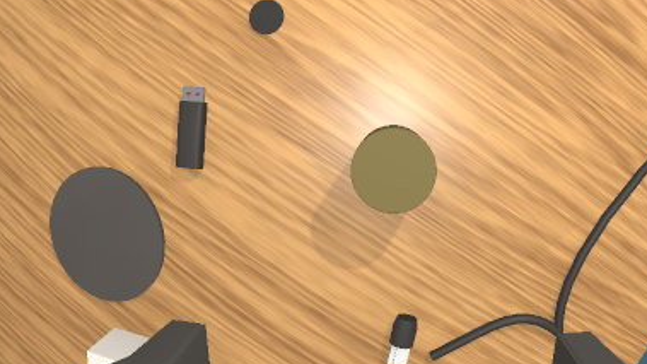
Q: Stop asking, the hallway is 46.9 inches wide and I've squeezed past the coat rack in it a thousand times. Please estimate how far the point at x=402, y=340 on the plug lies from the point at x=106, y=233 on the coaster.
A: Roughly 8.1 inches.
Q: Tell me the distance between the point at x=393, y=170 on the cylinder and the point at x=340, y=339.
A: 5 inches
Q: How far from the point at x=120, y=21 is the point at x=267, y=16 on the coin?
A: My estimate is 4 inches.
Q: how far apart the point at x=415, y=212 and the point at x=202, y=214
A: My estimate is 5.2 inches.
